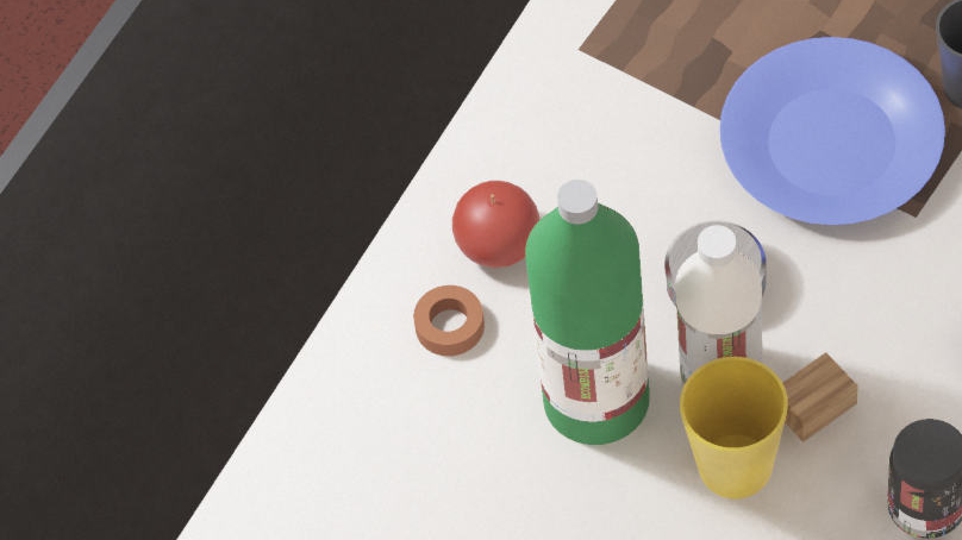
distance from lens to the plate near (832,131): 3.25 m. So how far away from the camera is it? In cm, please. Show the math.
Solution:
Distance from the camera ≈ 325.0 cm (your figure)
No estimate is needed, so the answer is 325.0 cm.
